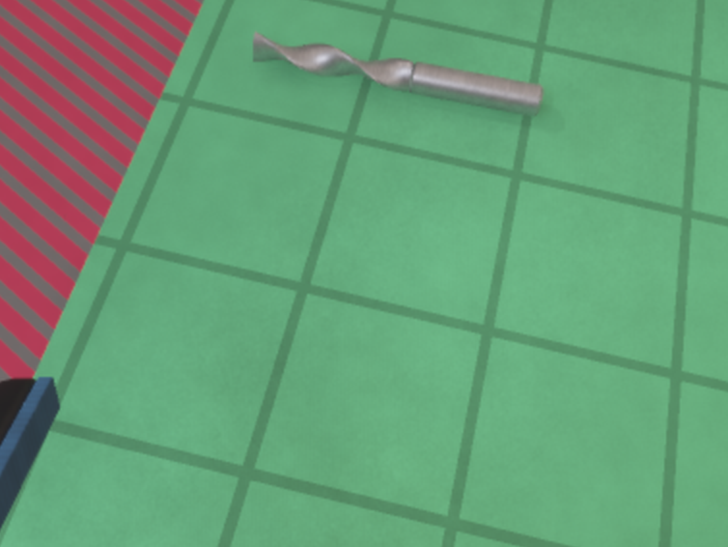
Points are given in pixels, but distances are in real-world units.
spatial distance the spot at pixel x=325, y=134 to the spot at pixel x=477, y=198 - 5 cm
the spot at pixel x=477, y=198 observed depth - 25 cm
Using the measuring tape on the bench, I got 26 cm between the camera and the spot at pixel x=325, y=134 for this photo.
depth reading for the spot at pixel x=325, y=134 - 26 cm
